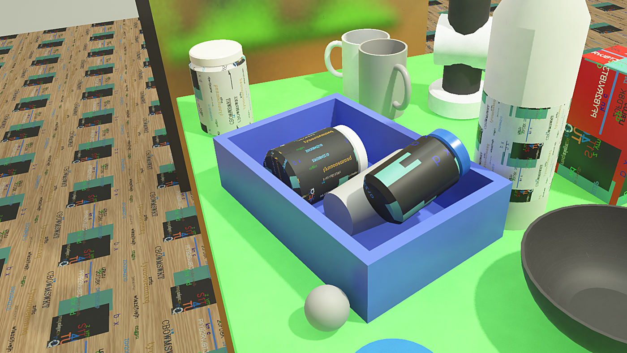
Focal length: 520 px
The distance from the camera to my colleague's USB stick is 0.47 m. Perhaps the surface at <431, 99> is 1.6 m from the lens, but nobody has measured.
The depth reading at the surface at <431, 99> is 0.84 m.
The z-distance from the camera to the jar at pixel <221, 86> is 0.77 m.
